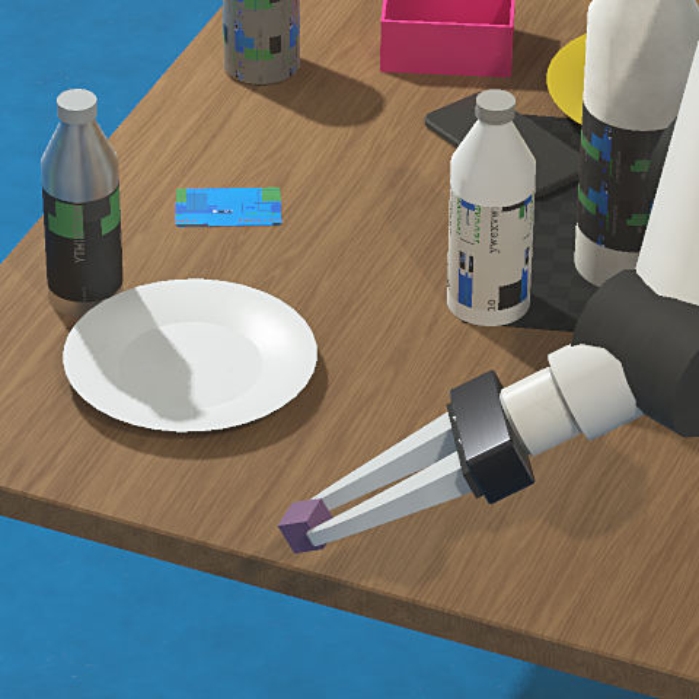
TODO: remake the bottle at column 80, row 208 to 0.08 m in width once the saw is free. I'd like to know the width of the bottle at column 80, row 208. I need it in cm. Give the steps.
Distance from the camera ≈ 275.2 cm
Opposite edges: (42, 204), (119, 201)
Size in the image = √((119 − 42)² + (204 − 201)²) = 77 px
Focal length ≈ 3570 px
Real size = distance from the camera × size in the image / focal length = 275.2 × 77 / 3570 = 5.9 cm
